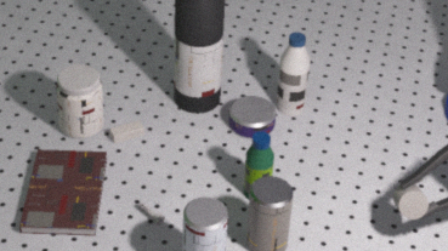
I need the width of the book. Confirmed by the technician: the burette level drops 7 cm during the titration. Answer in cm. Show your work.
Depth ~ 158.7 cm
Edges: (29, 187), (100, 198)
Apparent size = sqrt((100 - 29)**2 + (198 - 187)**2) = 72 px
Focal length ~ 960 px
Physical size = depth * apparent size / focal length = 158.7 * 72 / 960 = 11.9 cm
